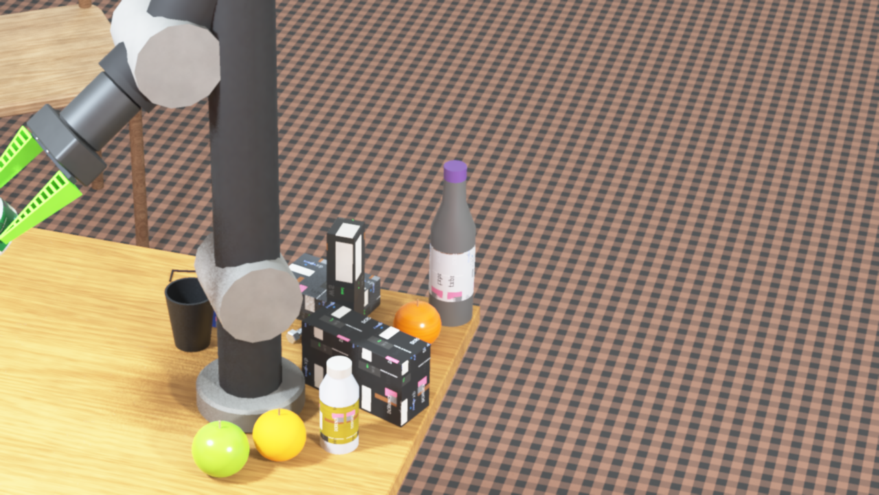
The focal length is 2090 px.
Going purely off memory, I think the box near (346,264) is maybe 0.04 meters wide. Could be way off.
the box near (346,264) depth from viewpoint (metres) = 2.66
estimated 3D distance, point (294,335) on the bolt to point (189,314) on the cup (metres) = 0.15
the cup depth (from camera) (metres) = 2.7
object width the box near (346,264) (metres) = 0.05
